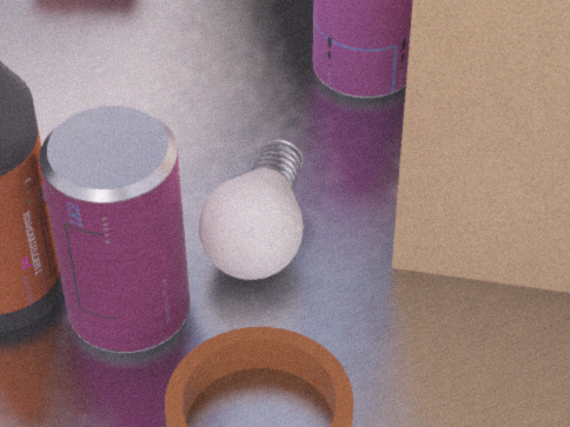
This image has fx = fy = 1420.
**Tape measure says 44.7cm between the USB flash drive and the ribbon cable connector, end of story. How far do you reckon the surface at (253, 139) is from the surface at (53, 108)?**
12.7cm

